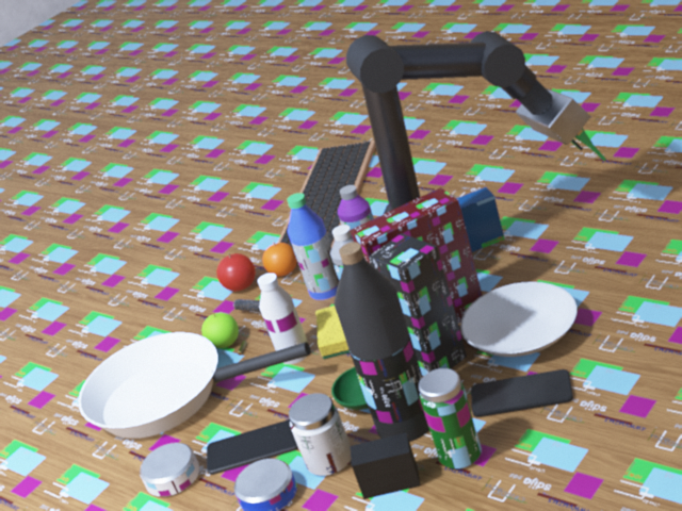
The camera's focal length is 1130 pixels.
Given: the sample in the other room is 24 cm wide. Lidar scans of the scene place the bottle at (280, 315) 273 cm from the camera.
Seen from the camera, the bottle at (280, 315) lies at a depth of 273 cm.
